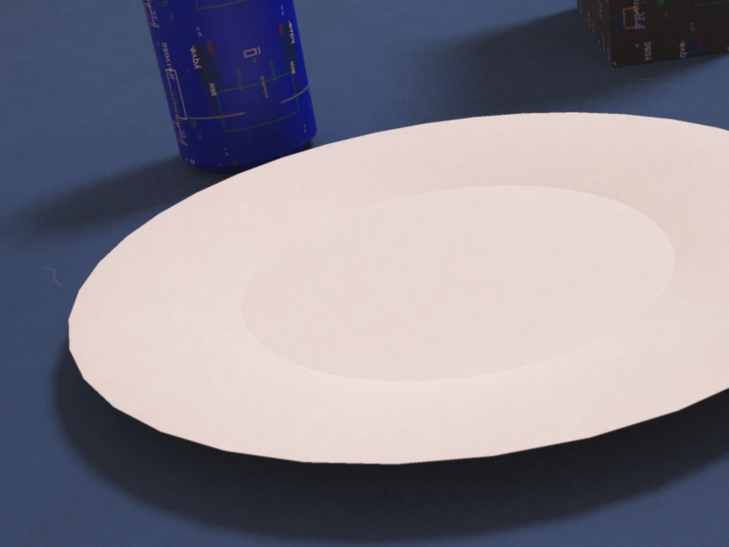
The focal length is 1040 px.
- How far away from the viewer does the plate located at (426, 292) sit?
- around 30.3 cm
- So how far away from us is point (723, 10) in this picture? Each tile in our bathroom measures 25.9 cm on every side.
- around 48 cm
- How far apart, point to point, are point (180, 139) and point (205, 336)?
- around 17.5 cm
